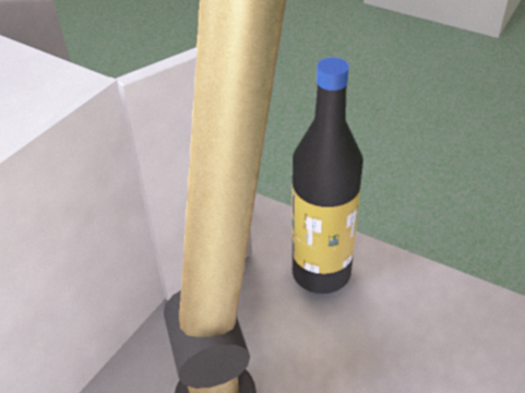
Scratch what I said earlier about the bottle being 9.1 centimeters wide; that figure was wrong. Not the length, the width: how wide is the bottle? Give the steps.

Distance from the camera ≈ 68.5 cm
Opposite edges: (292, 175), (361, 176)
Size in the image = √((361 − 292)² + (176 − 175)²) = 69 px
Focal length ≈ 650 px
Actual size = distance from the camera × size in the image / focal length = 68.5 × 69 / 650 = 7.3 cm
